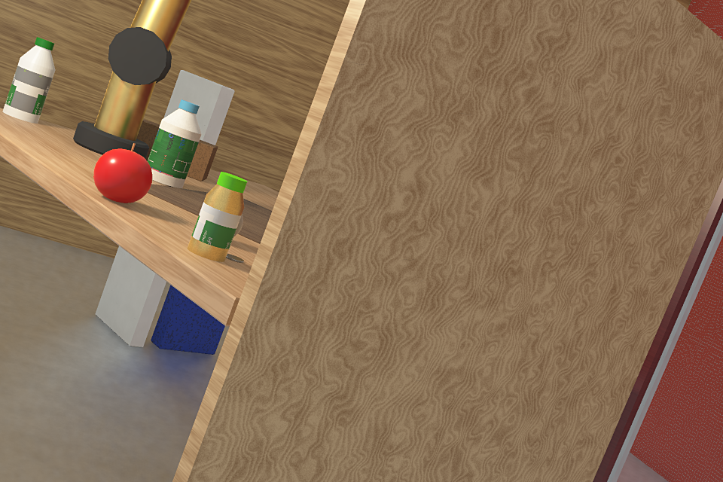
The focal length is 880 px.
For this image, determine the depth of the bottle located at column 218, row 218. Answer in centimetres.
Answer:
About 93 cm
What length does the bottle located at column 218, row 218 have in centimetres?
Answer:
About 9.2 cm
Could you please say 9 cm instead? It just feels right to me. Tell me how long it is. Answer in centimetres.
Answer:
About 9.2 cm
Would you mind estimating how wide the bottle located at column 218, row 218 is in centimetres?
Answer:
About 4.1 cm
